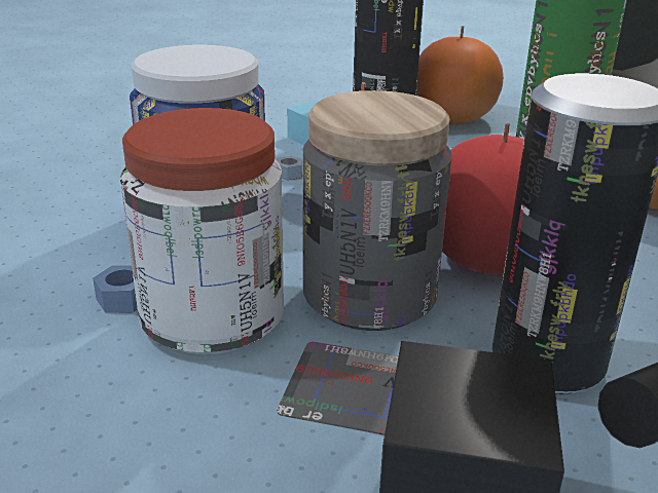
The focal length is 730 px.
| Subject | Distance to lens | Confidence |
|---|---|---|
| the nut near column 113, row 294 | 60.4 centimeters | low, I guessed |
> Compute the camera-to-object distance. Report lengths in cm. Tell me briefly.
The camera is 37.6 centimeters from the nut near column 113, row 294.
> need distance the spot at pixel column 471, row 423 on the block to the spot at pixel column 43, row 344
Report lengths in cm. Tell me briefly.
That's roughly 22.1 centimeters.
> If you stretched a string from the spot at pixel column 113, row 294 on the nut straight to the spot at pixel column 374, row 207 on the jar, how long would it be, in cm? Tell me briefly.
14.5 centimeters or so.
